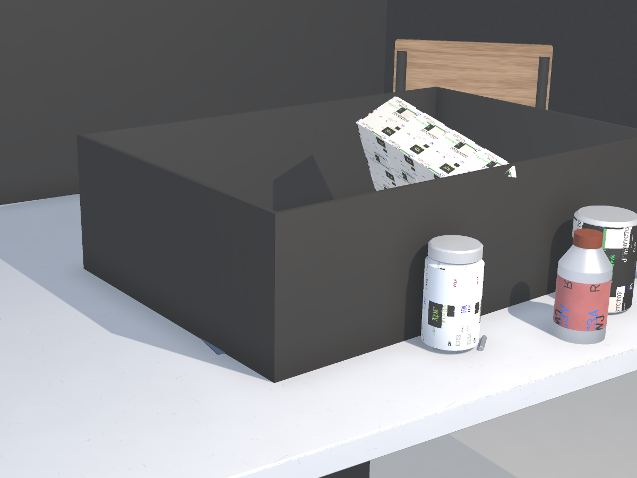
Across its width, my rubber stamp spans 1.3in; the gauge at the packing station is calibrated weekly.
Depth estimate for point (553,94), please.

149.9in

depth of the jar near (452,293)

41.9in

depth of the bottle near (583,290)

43.3in

